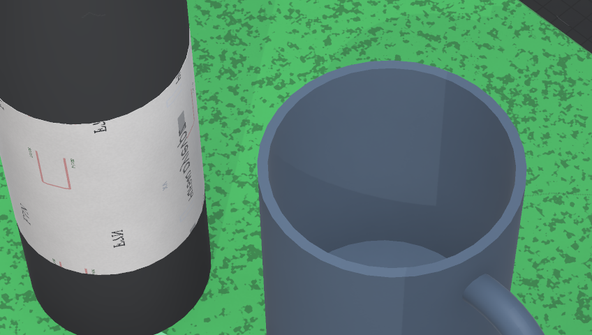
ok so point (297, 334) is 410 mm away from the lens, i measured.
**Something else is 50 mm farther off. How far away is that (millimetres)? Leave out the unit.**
460

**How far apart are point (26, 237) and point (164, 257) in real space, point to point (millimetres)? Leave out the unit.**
32

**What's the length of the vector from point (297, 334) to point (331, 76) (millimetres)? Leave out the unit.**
58

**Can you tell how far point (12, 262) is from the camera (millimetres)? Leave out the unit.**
465

